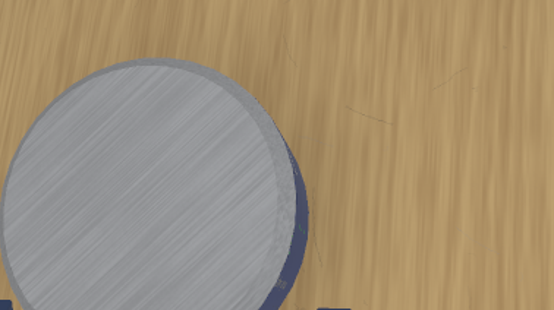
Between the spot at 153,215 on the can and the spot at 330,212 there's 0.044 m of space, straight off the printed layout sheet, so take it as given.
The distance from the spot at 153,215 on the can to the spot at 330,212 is 0.044 m.
